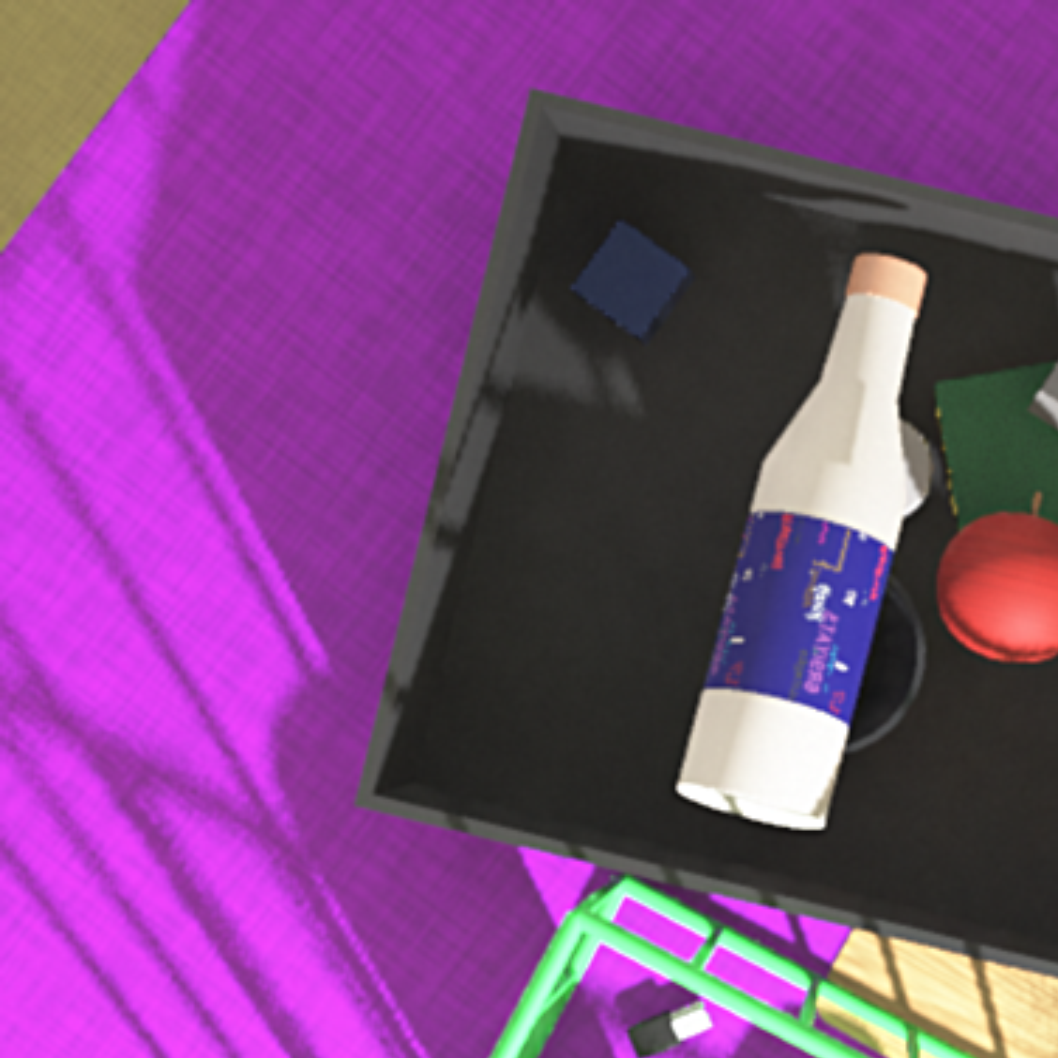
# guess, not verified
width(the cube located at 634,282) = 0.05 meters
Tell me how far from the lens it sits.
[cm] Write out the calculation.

Real size ≈ 4.1 cm
Edge pixels: (594, 254), (672, 310)
Size in the image = sqrt((672 - 594)^2 + (310 - 254)^2) = 96 px
Focal length ≈ 3380 px
Distance = focal length * real size / size in the image = 3380 * 4.1 / 96 = 144.4 cm
